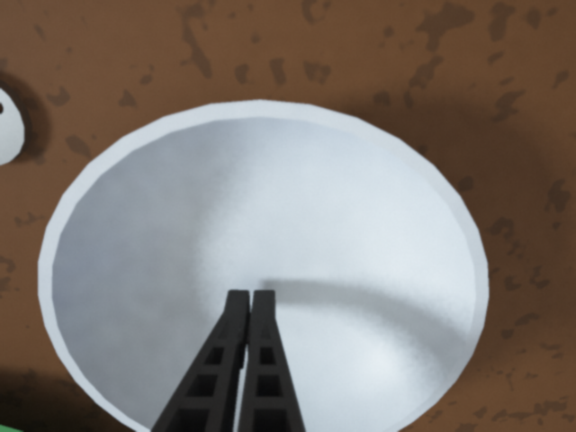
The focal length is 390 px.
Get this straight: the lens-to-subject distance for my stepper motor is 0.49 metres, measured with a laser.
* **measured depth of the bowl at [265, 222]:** 0.11 metres.
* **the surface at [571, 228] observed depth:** 0.11 metres.
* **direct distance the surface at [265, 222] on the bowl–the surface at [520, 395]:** 0.12 metres.
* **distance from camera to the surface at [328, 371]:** 0.12 metres.
